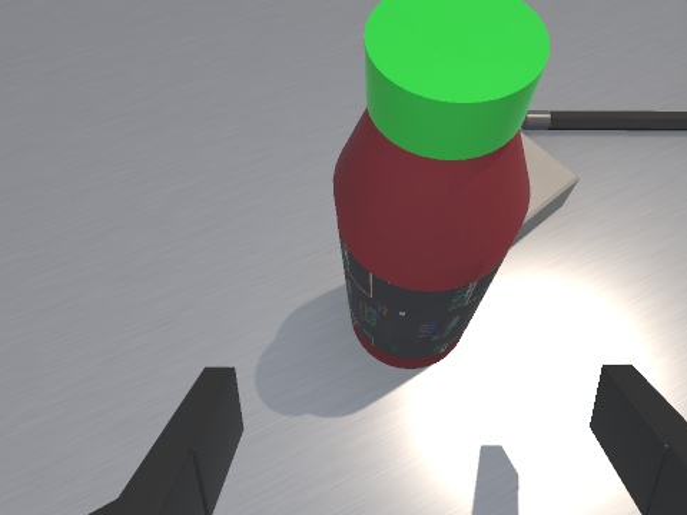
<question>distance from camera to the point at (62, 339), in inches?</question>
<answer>7.5 in</answer>
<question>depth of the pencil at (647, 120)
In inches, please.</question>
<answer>8.4 in</answer>
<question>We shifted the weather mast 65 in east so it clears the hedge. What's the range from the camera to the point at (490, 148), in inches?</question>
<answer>3 in</answer>
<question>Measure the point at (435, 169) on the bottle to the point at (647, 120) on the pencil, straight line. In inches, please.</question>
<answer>7.6 in</answer>
